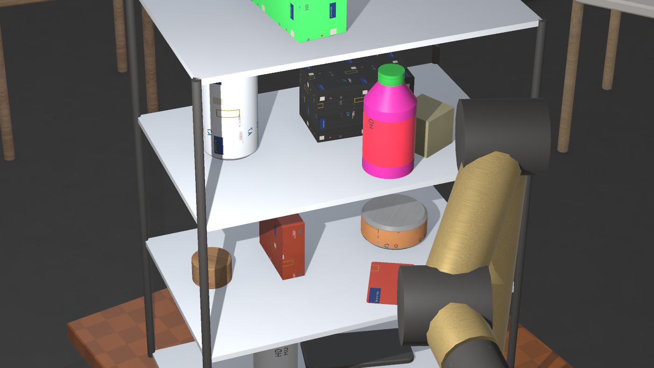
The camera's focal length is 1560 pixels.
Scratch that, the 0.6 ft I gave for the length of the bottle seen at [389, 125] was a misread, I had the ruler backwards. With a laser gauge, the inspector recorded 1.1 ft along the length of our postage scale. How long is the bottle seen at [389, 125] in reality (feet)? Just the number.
0.4

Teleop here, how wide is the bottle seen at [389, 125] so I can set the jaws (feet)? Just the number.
0.2

